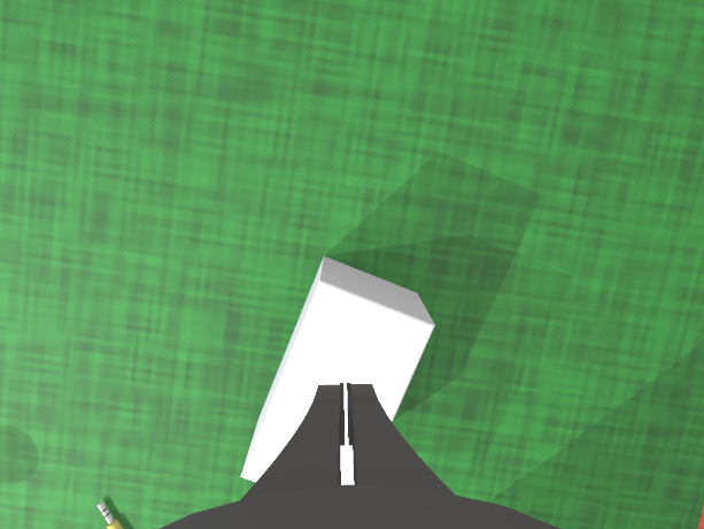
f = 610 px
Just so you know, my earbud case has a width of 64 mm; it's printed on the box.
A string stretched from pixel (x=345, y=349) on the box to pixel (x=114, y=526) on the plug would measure 195 mm.
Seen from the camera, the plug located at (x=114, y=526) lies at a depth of 355 mm.
